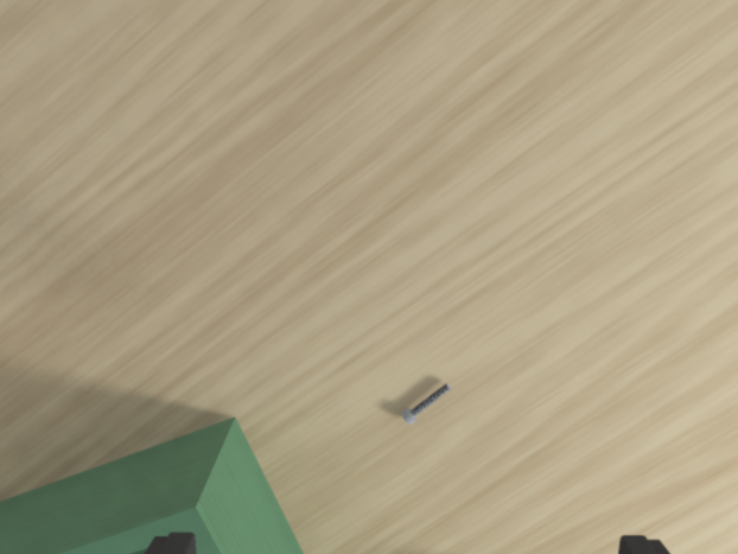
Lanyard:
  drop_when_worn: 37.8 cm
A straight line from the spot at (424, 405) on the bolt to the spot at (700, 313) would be 10.1 cm long.
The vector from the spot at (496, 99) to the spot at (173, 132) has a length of 10.5 cm.
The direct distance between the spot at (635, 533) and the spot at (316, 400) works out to 13.4 cm.
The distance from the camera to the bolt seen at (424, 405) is 23.5 cm.
